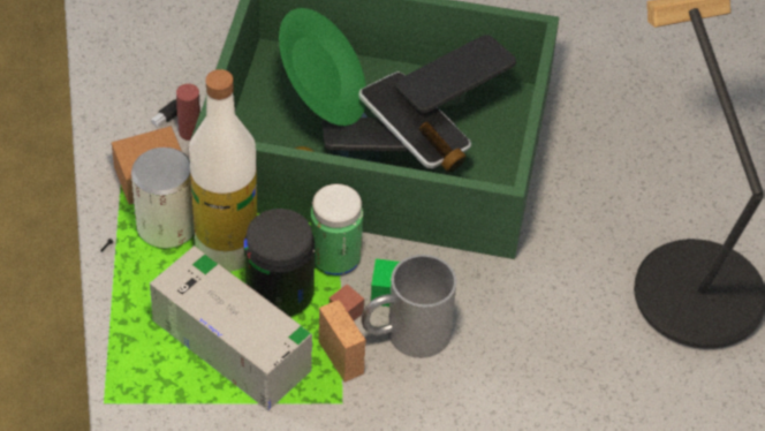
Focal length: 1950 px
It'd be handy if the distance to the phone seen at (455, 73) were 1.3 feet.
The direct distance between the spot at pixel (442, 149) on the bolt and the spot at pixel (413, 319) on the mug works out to 0.8 feet.
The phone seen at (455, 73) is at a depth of 7.9 feet.
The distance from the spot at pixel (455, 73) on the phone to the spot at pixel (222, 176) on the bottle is 1.2 feet.
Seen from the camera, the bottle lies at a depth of 7.3 feet.
